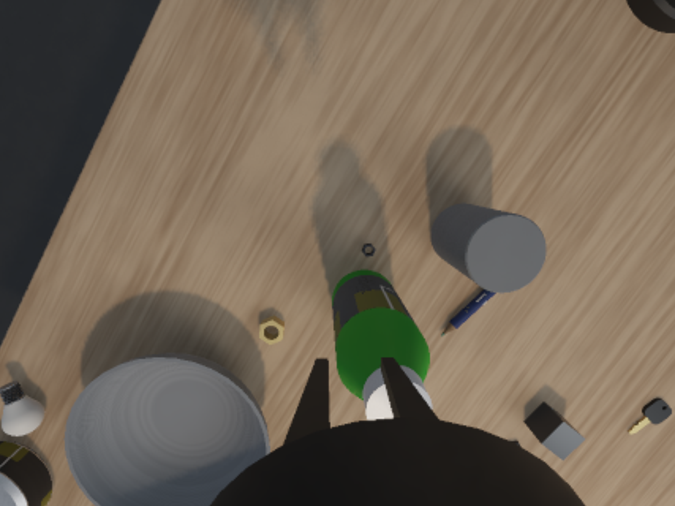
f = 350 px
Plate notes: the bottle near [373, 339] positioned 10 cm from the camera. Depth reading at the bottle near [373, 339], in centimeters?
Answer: 10 cm
